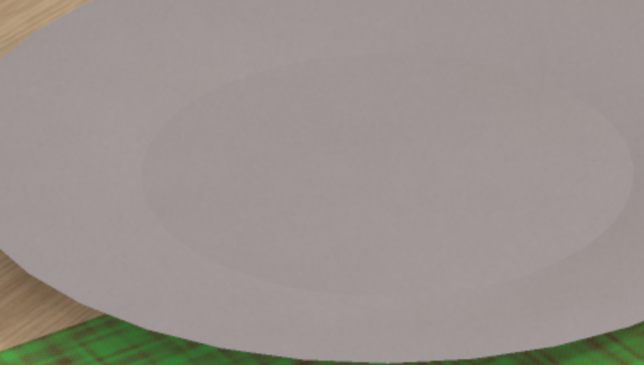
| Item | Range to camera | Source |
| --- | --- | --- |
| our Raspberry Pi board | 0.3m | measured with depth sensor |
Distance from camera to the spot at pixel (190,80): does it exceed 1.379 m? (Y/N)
N
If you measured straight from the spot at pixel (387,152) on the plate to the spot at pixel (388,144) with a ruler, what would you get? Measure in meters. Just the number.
0.005
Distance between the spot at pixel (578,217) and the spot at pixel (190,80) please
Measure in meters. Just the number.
0.139
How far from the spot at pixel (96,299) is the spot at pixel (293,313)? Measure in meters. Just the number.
0.052
